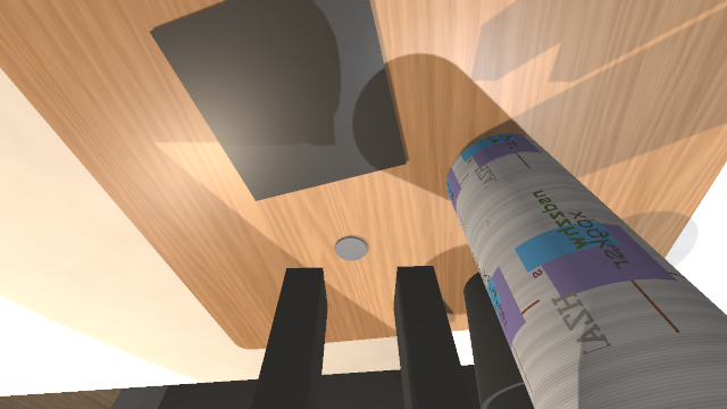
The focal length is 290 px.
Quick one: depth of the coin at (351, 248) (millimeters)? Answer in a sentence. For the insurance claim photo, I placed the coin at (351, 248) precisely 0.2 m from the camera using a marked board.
The distance from the camera to the coin at (351, 248) is 200 mm.
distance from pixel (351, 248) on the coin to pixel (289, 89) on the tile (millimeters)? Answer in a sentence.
Between pixel (351, 248) on the coin and pixel (289, 89) on the tile, the distance is 108 mm.
